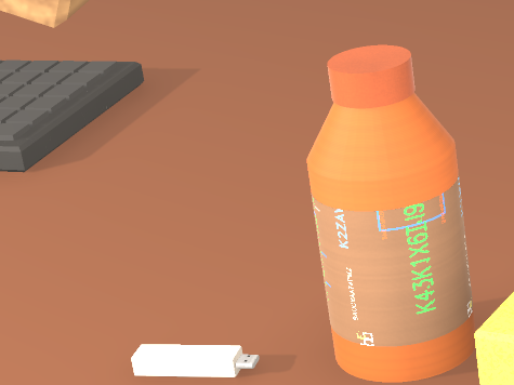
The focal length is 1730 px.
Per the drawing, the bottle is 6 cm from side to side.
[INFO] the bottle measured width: 6 cm.
